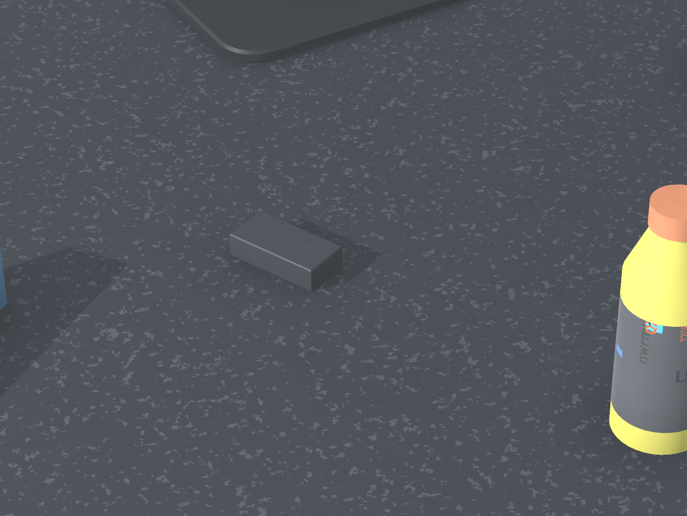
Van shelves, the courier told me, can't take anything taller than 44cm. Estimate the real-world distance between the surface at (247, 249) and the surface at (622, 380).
~25.2cm
